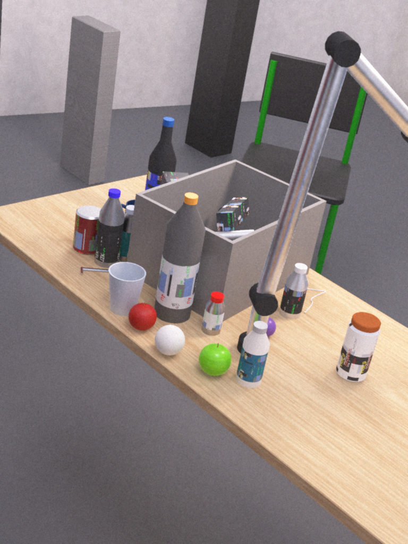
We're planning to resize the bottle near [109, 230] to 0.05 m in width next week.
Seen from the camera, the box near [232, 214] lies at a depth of 2.11 m.
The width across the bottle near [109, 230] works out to 0.06 m.
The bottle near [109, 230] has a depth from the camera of 2.15 m.
